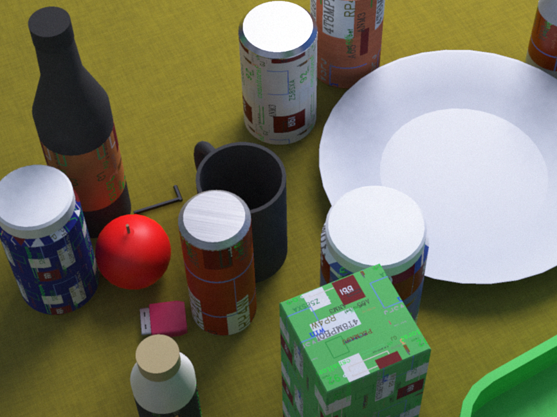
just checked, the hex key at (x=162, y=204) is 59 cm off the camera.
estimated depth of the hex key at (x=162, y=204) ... 59 cm
